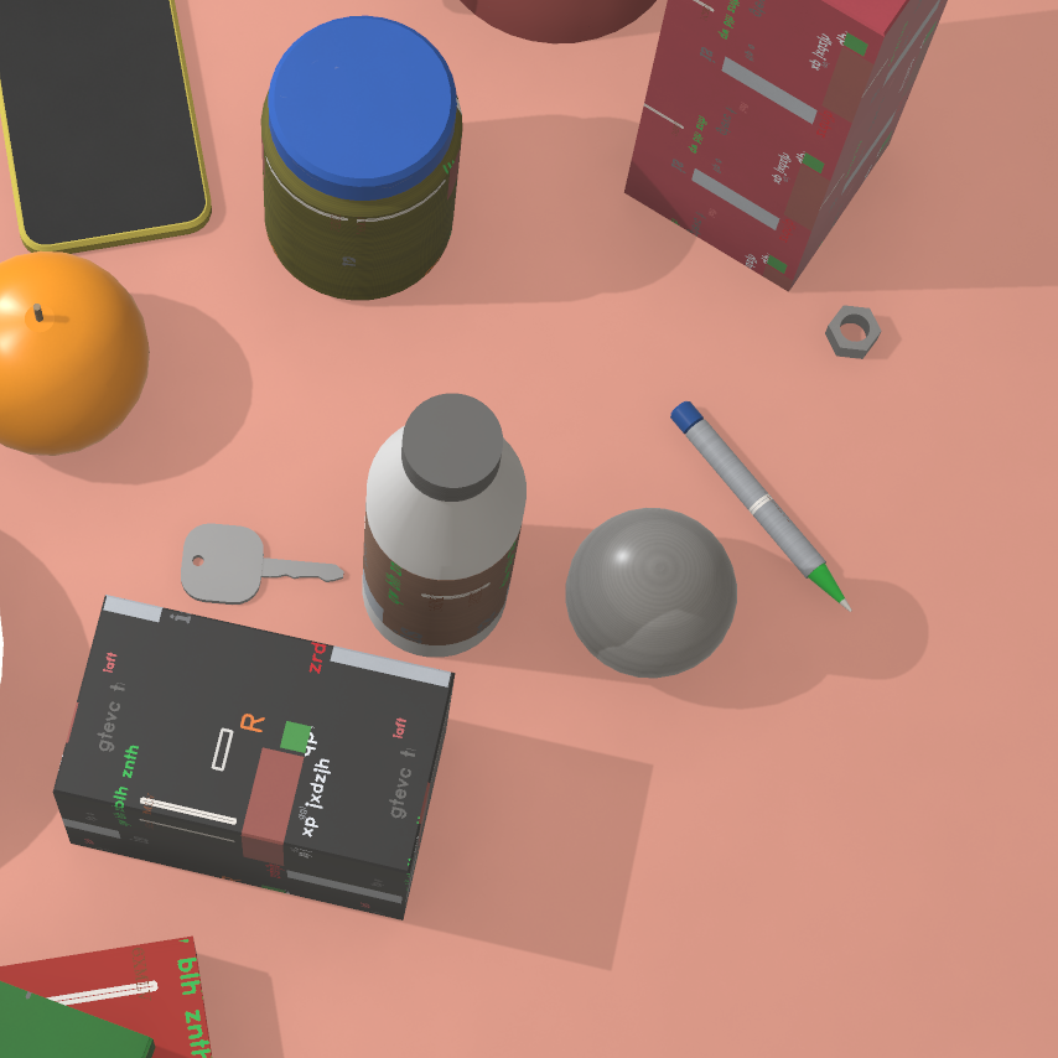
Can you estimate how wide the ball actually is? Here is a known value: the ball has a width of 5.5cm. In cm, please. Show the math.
Real size = 5.5 cm (as stated)
So the width is 5.5 cm.
